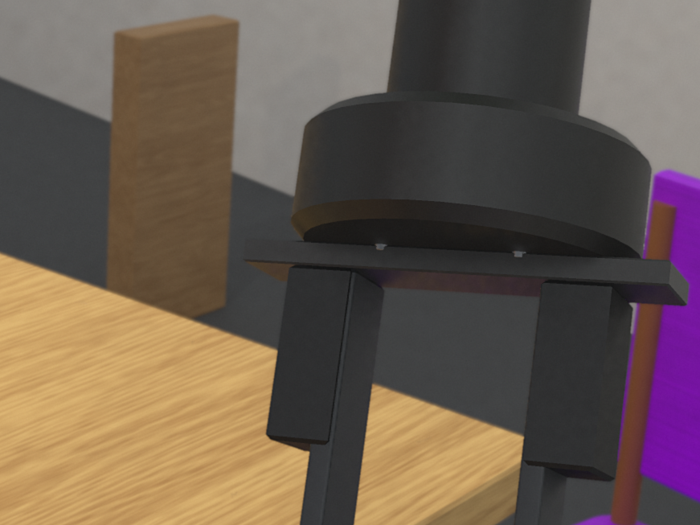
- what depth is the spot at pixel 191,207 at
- 355.6 centimetres
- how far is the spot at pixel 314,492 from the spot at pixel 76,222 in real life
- 385.7 centimetres
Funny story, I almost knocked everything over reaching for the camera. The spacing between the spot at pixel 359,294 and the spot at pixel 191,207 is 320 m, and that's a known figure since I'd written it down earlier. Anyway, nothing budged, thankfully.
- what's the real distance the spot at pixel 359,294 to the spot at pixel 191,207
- That 320 m doesn't fit this picture. I'd estimate 315.5 centimetres.
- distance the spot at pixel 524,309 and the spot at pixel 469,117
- 349 centimetres
